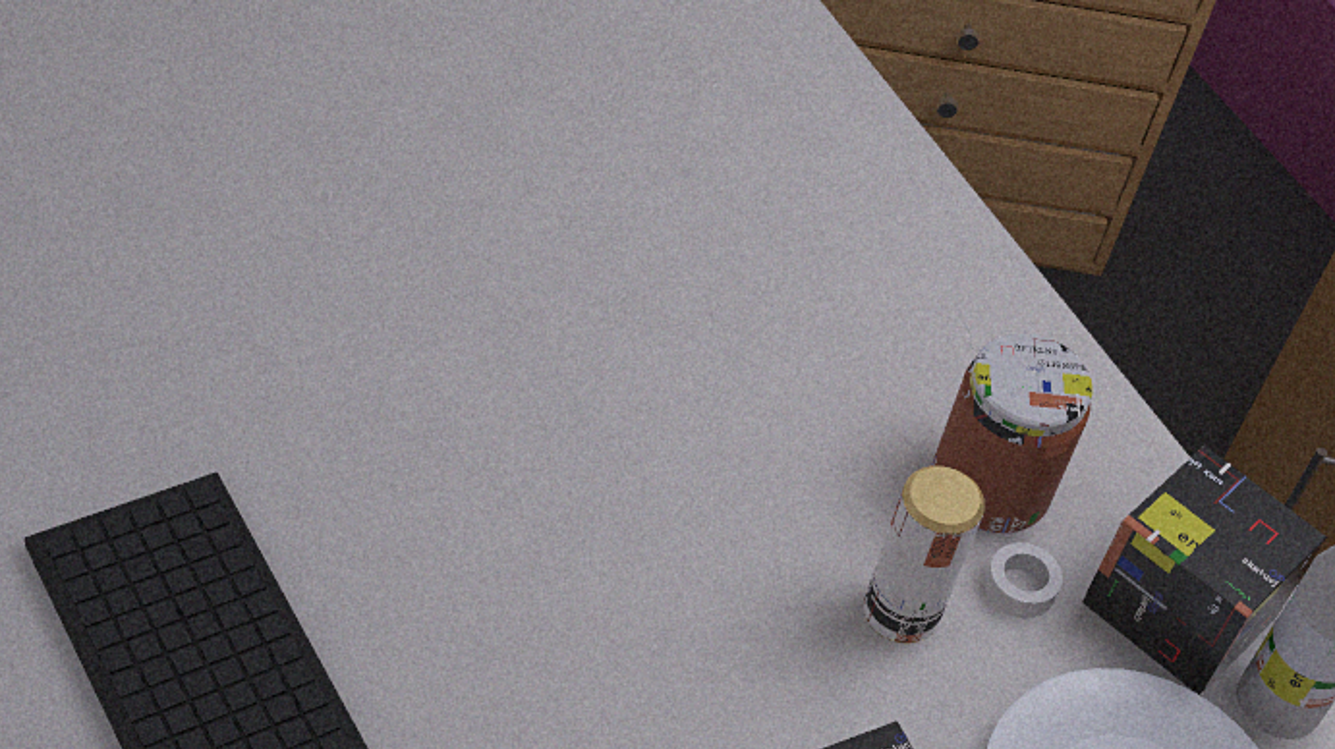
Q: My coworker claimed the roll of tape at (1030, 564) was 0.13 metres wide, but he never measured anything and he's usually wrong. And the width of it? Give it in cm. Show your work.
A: Depth ≈ 148.3 cm
Edge pixels: (992, 565), (1055, 597)
Apparent size = √((1055 − 992)² + (597 − 565)²) = 71 px
Focal length ≈ 2180 px
Real size = depth × apparent size ÷ focal length = 148.3 × 71 ÷ 2180 = 4.8 cm
